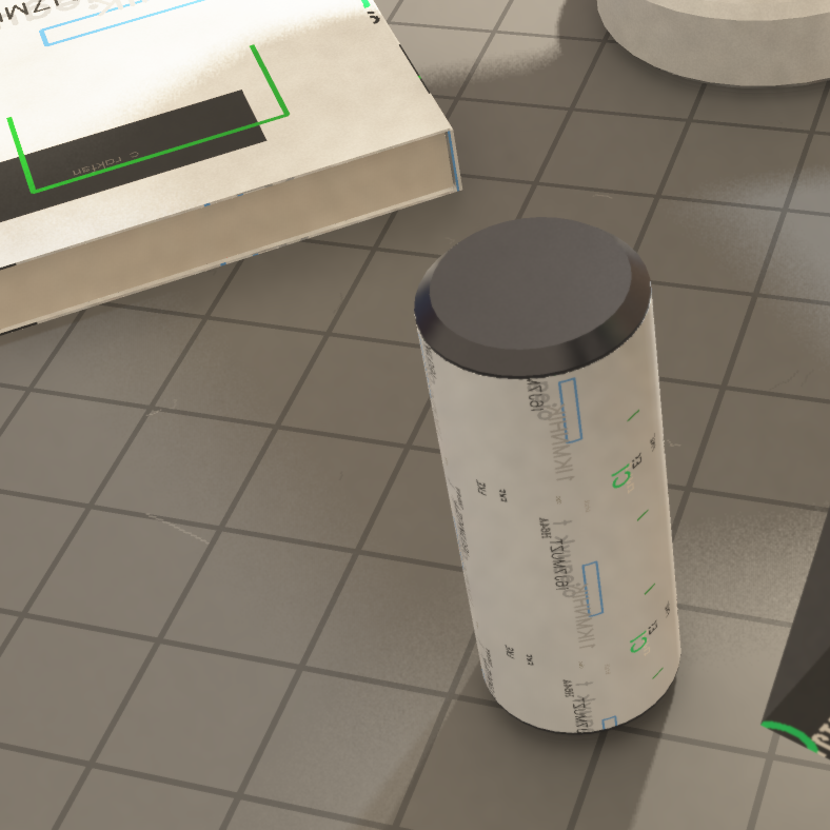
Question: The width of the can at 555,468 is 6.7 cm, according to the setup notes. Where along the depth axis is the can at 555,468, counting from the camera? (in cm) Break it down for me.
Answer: True size = 6.7 cm (from the question)
Endpoints: (446, 485), (665, 467)
Size in pixels = √((665 - 446)² + (485 - 467)²) = 220 px
Focal length ≈ 2030 px
Depth = focal length × true size / size in pixels = 2030 × 6.7 / 220 = 61.8 cm
